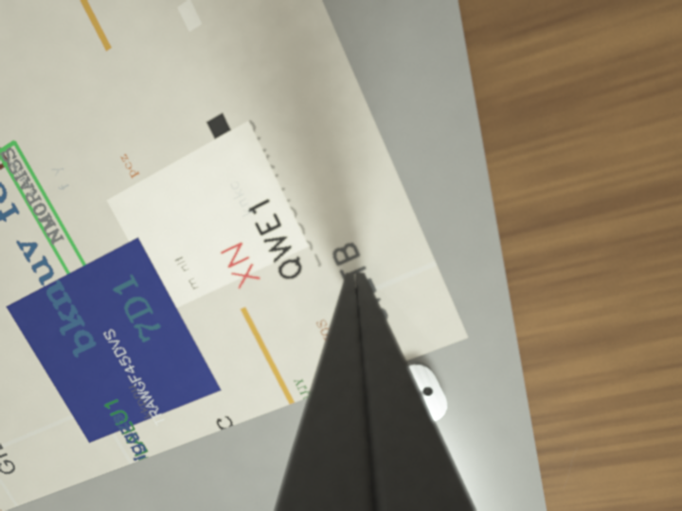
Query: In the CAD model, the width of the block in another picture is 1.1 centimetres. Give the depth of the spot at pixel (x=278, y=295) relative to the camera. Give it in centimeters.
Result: 10.2
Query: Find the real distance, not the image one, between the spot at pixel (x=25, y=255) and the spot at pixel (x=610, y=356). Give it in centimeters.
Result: 22.2
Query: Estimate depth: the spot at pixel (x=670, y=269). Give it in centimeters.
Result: 9
